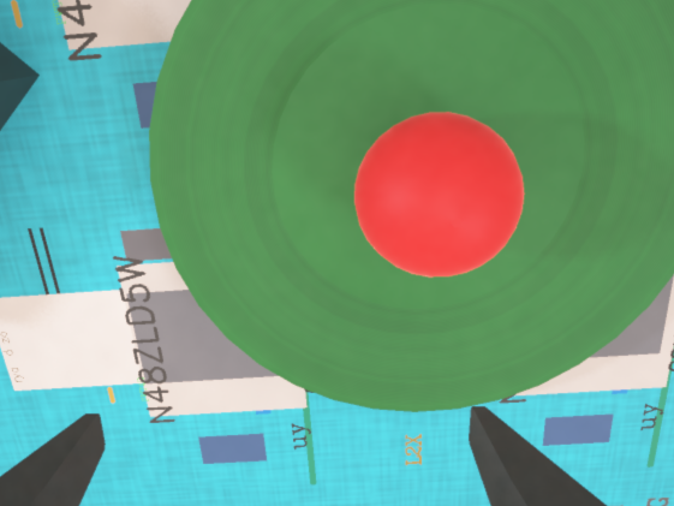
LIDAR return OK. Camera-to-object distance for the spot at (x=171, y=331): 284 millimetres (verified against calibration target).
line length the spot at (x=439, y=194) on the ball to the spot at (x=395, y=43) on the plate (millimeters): 81
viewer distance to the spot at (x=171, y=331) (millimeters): 284
